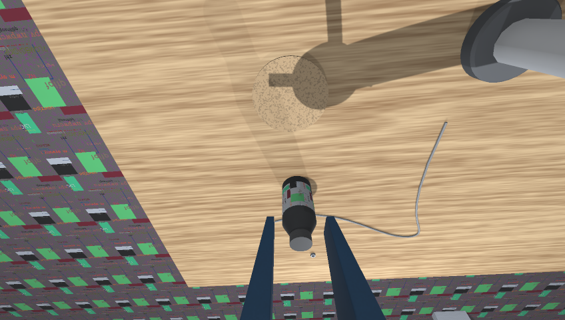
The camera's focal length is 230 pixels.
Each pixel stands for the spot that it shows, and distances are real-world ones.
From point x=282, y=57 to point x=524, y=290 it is 282 cm.
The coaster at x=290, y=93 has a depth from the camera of 29.9 cm.
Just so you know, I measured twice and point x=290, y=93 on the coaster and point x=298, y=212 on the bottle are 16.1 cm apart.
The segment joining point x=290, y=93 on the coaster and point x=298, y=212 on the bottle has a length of 16.1 cm.
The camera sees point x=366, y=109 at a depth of 31.6 cm.
